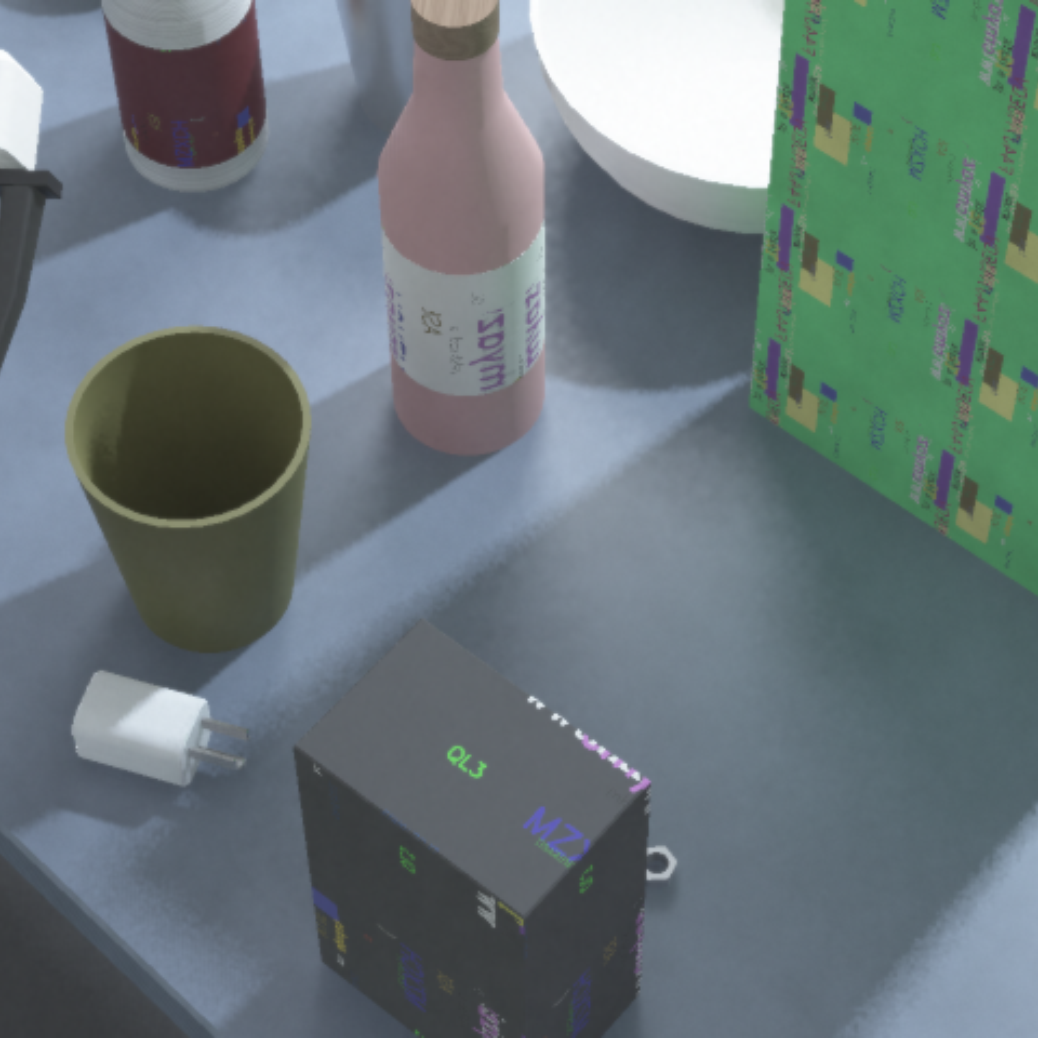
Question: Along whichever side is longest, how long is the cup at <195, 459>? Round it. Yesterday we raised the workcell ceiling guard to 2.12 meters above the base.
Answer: about 0.12 meters

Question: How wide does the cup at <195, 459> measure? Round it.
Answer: about 0.08 meters

